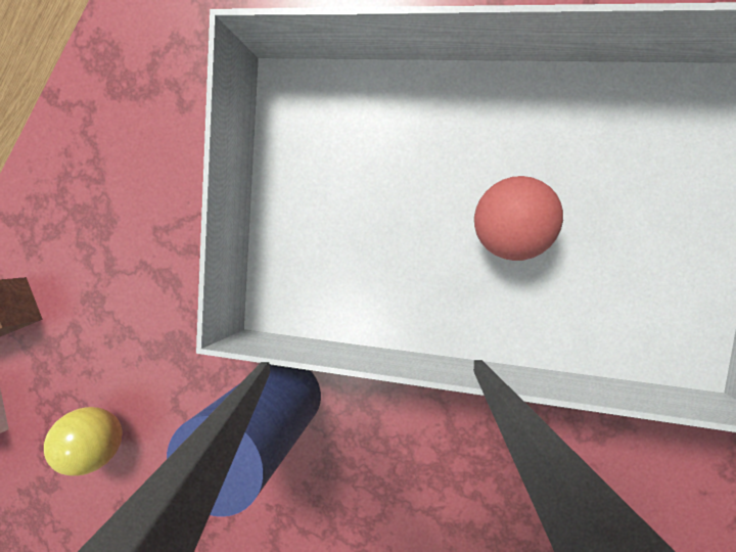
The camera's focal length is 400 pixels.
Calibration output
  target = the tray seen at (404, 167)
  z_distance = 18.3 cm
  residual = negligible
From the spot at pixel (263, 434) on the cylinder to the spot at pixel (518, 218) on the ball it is 12 cm.
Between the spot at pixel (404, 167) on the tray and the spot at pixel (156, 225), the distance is 13.3 cm.
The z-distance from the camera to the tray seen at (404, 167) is 18.3 cm.
